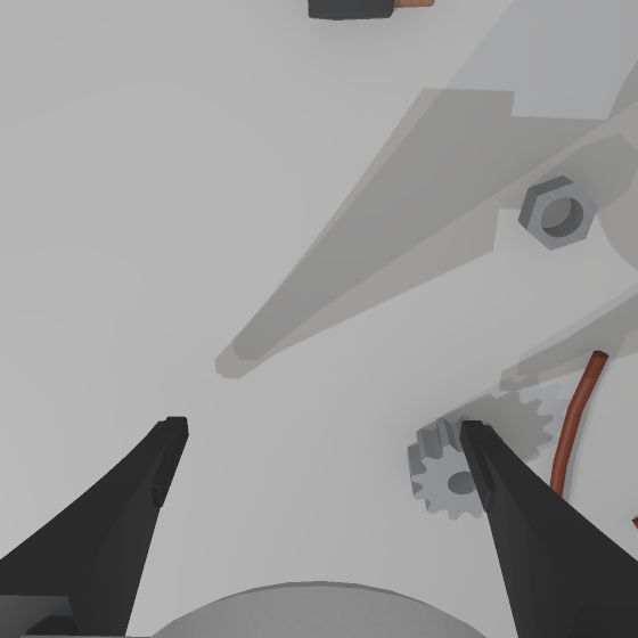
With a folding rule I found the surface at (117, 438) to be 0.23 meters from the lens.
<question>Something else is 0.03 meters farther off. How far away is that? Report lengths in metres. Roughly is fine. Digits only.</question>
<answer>0.26</answer>
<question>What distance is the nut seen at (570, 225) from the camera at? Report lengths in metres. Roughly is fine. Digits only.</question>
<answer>0.17</answer>
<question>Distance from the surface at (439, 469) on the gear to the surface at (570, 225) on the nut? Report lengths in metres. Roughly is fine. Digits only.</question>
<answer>0.1</answer>
